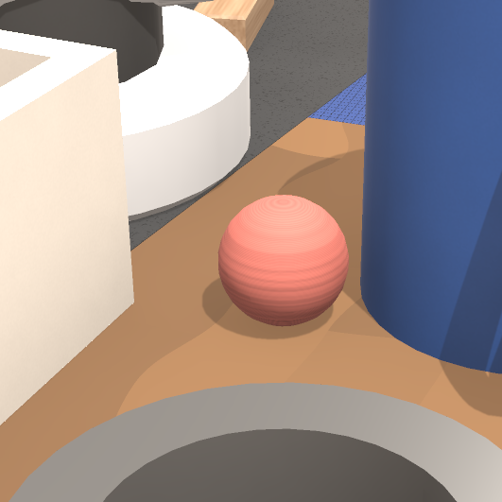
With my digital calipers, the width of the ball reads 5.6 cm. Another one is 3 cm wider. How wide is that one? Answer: That comes to 8.6 cm.
